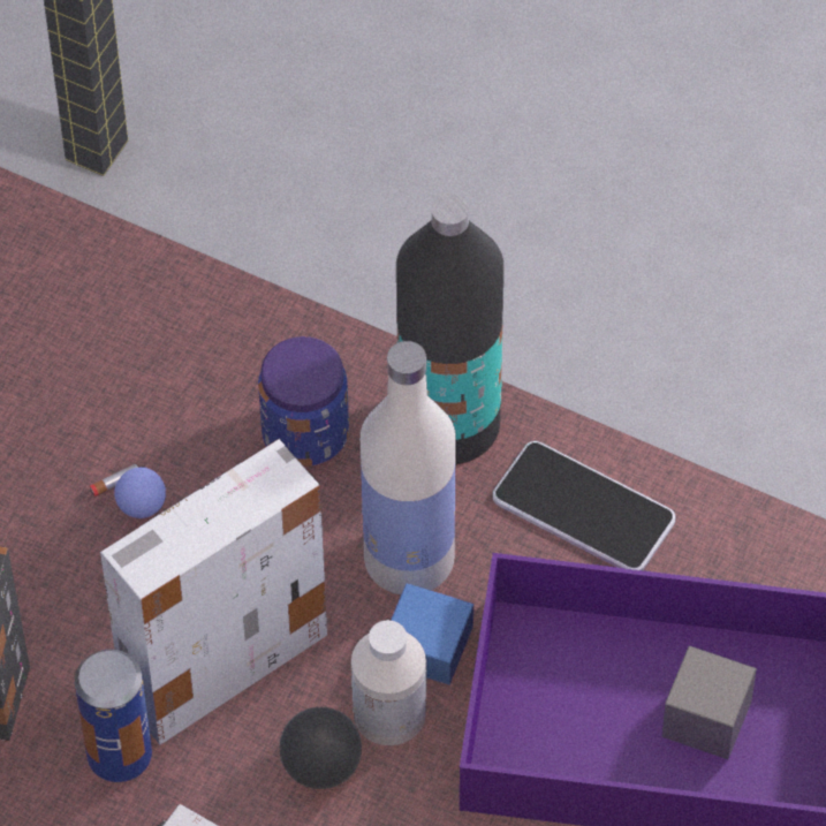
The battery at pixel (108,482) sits 3.26 metres from the camera.
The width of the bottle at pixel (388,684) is 0.06 metres.
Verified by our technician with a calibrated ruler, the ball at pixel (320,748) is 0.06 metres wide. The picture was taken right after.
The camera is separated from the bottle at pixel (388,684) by 2.8 metres.
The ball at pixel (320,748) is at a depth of 2.81 metres.
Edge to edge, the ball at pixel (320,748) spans 0.06 metres.
